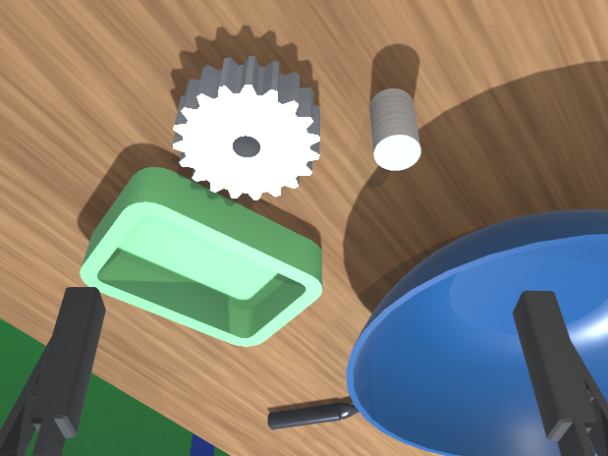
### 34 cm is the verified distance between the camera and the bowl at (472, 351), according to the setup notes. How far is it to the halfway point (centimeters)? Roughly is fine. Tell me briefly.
Going by the figure you gave, it's 17 cm.

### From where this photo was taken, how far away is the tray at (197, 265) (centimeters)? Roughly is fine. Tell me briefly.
30 cm.

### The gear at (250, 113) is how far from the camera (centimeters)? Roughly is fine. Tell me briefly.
22 cm from the camera.

